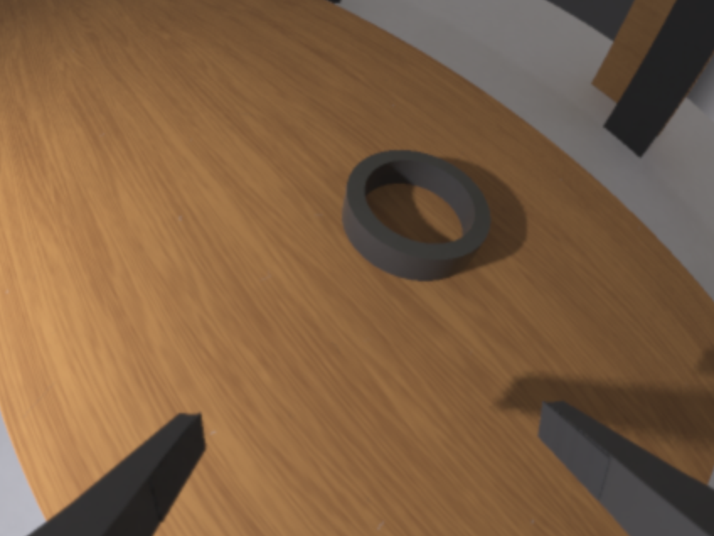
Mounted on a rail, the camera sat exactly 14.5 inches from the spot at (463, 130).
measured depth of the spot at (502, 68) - 83.6 inches
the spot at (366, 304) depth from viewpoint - 9.7 inches
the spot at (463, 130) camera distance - 14.5 inches
